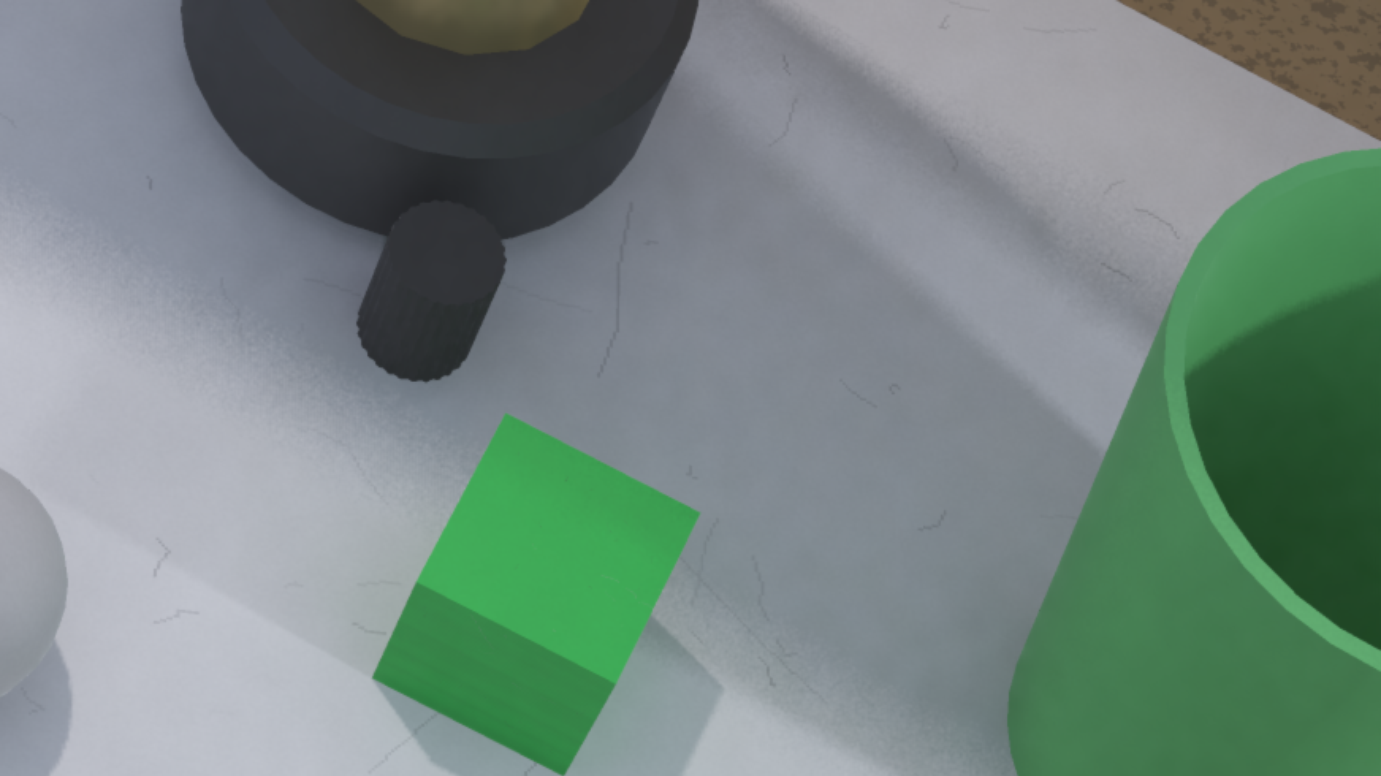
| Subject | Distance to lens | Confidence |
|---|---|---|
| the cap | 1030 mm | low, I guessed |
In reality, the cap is 19 mm wide.
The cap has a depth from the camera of 751 mm.
